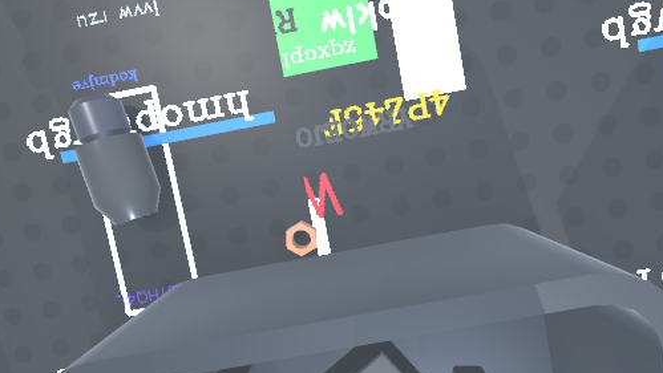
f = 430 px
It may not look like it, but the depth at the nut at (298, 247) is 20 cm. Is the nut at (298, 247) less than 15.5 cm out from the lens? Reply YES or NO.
NO
